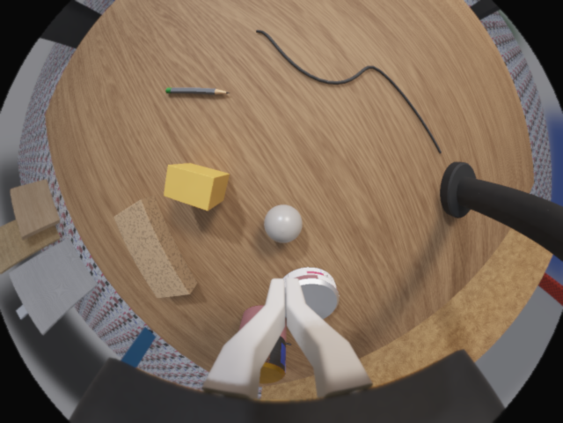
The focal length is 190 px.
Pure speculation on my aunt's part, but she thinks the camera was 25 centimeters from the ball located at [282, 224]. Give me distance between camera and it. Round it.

Approximately 19 centimeters.

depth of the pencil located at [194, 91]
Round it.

Approximately 18 centimeters.

